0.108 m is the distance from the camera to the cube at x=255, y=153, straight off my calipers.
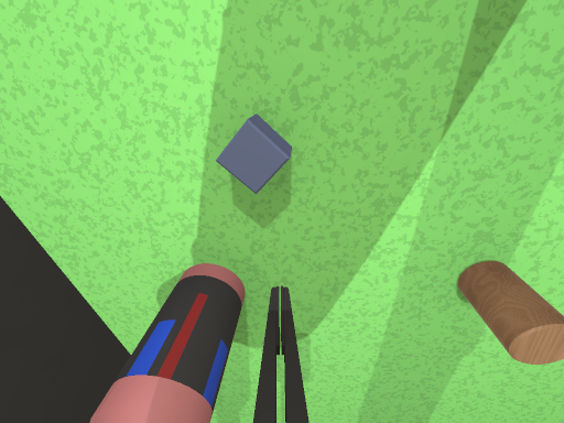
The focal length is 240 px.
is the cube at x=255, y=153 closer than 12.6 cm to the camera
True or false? True.
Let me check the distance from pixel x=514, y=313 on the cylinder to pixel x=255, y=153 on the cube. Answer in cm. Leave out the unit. 15.4
